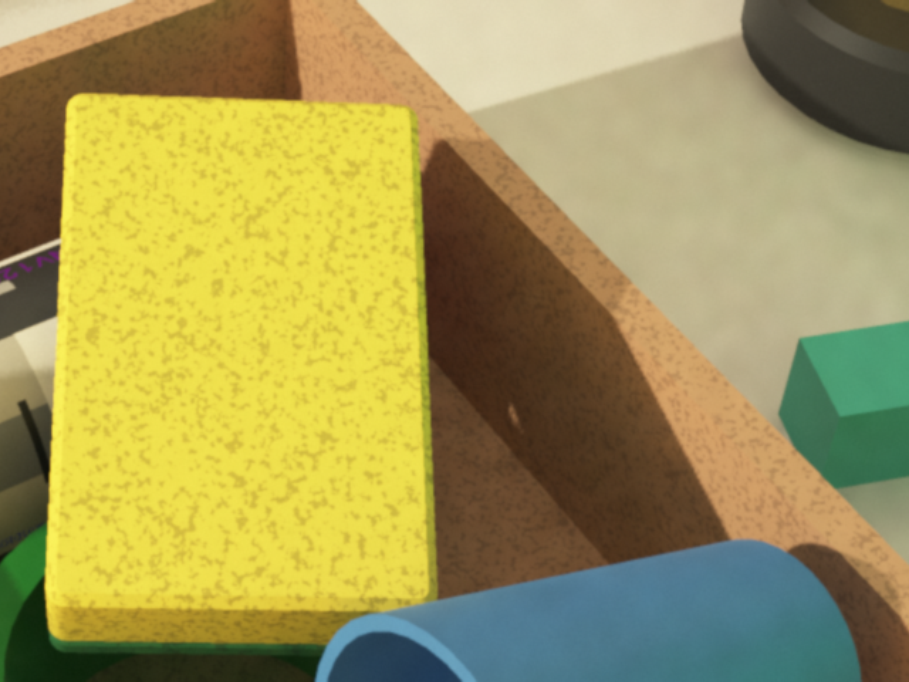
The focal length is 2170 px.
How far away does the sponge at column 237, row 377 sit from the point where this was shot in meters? 0.426 m
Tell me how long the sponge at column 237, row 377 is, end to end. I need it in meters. 0.115 m
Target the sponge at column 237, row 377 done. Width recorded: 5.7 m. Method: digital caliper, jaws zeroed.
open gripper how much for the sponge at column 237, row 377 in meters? Roughly 0.073 m. The 5.7 m figure must have the wrong number or unit.
